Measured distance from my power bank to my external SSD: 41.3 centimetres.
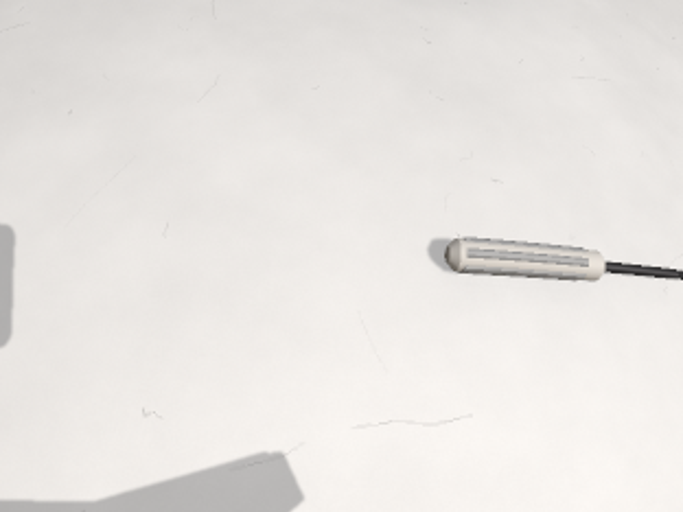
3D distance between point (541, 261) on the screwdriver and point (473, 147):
6.4 centimetres
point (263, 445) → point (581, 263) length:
12.7 centimetres
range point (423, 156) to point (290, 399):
11.2 centimetres
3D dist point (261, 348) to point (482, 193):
10.6 centimetres
